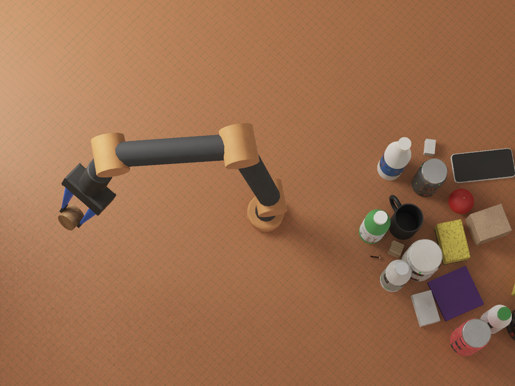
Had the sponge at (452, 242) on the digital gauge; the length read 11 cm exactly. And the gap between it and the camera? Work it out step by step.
Real size ~ 11.0 cm, as given
Endpoints: (447, 222), (457, 261)
Apparent size = sqrt((457 - 447)**2 + (261 - 222)**2) = 40 px
Focal length ~ 1500 px
Distance from the camera = focal length * real size / apparent size = 1500 * 11.0 / 40 = 412.5 cm
